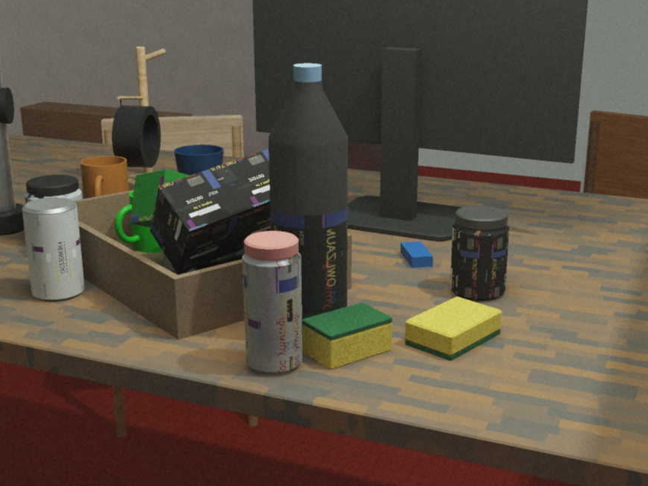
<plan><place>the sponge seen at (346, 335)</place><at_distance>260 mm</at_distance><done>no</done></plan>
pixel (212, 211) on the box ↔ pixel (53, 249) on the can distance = 223 mm
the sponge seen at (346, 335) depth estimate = 985 mm
